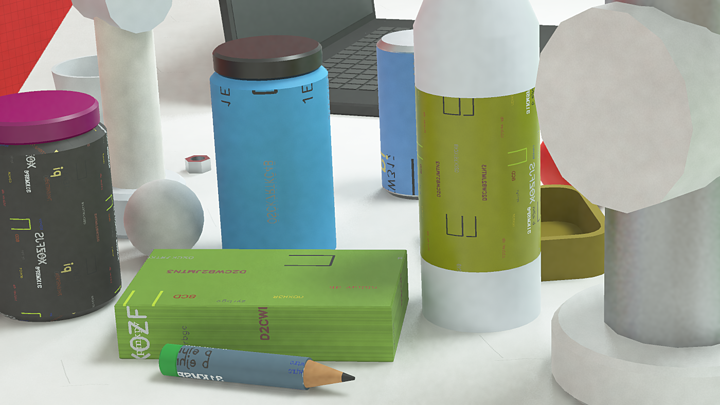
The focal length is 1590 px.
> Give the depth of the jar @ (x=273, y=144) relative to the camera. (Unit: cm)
105.9 cm
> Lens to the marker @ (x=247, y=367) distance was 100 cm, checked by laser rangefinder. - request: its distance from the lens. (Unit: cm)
100 cm
